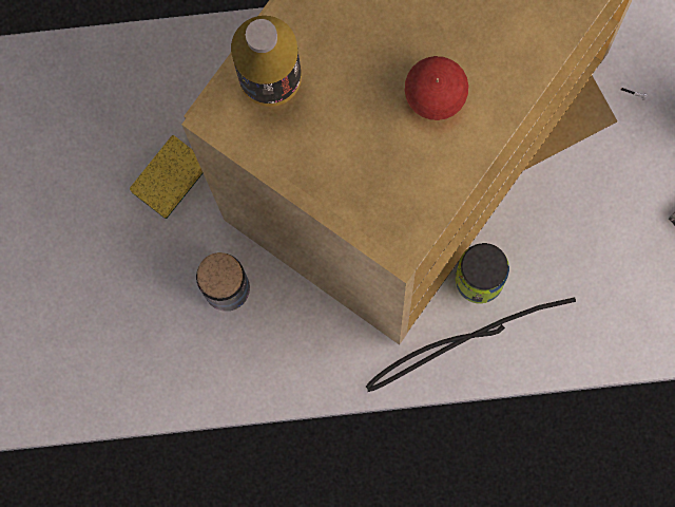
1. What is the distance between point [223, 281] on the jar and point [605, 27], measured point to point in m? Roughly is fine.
As the crow flies, point [223, 281] on the jar to point [605, 27] is 0.6 meters.
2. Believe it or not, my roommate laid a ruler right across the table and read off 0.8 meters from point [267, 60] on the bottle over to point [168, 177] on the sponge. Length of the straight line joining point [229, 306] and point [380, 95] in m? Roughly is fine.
The Euclidean distance from point [229, 306] to point [380, 95] measures 0.7 meters.
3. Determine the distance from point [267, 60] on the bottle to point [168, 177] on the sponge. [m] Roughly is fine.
The distance from point [267, 60] on the bottle to point [168, 177] on the sponge is 0.8 meters.
